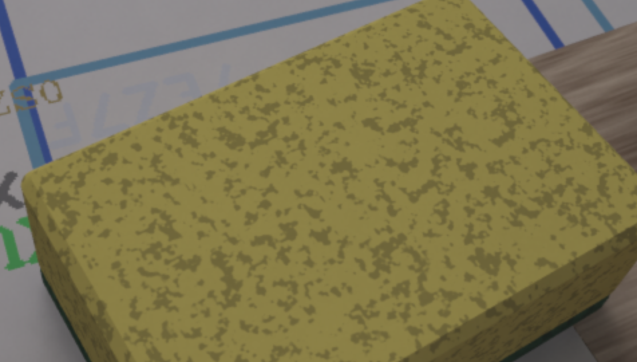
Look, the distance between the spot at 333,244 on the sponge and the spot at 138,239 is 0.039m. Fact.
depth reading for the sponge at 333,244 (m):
0.203
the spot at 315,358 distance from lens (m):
0.189
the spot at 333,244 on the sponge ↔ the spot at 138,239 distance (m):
0.039
